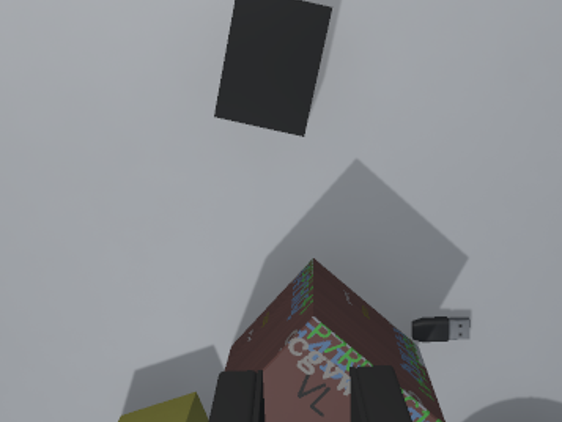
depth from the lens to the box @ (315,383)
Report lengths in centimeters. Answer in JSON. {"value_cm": 28.3}
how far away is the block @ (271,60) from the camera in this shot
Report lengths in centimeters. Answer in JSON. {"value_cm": 29.5}
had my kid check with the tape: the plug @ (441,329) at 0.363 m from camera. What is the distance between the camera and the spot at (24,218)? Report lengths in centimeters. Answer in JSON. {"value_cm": 36.8}
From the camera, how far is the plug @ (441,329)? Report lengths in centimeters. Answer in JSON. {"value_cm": 36.3}
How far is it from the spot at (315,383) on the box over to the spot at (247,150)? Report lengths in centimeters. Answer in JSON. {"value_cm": 13.3}
